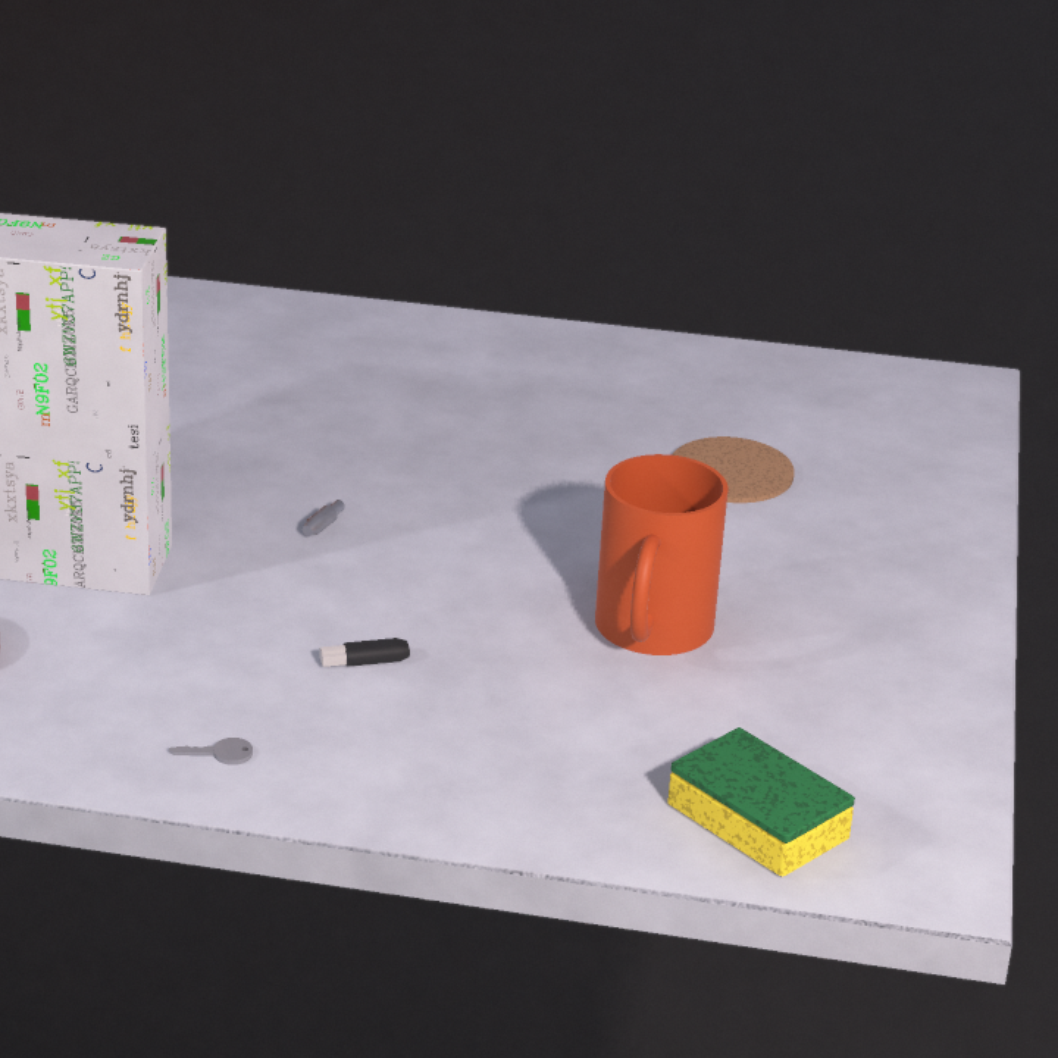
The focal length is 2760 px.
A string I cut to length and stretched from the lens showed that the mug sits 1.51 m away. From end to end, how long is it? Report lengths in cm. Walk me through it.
Distance = 151.0 cm (given)
Opposite edges: (649, 654), (669, 454)
Span in pixels = sqrt((669 - 649)^2 + (654 - 454)^2) = 201 px
Actual span = distance * span in pixels / focal length = 151.0 * 201 / 2760 = 11.0 cm
